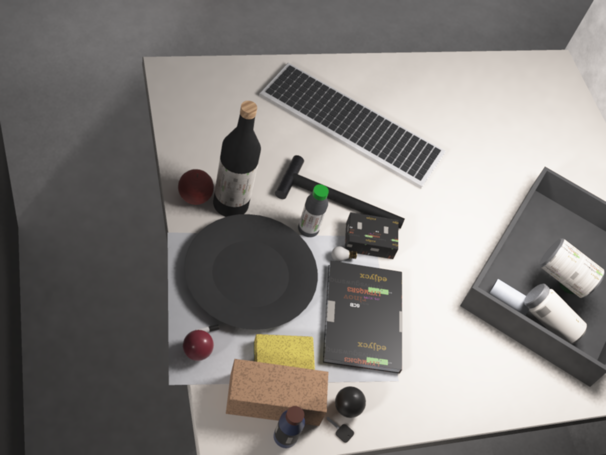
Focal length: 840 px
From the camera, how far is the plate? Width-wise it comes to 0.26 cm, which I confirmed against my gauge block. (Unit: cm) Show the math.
0.26 cm can't be right, so I'll go by the picture.
Physical size ≈ 26.5 cm
Endpoints: (186, 255), (316, 288)
Apparent size = √((316 − 186)² + (288 − 255)²) = 134 px
Depth = focal length × physical size ÷ apparent size = 840 × 26.5 ÷ 134 = 166.1 cm
